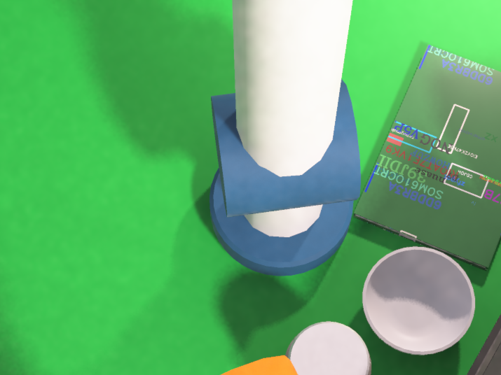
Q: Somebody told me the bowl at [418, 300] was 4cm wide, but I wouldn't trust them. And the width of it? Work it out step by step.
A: Distance from the camera ~ 113.2 cm
Endpoints: (378, 261), (458, 340)
Size in the image = sqrt((458 - 378)**2 + (340 - 261)**2) = 112 px
Focal length ~ 1190 px
Real size = distance from the camera * size in the image / focal length = 113.2 * 112 / 1190 = 10.7 cm
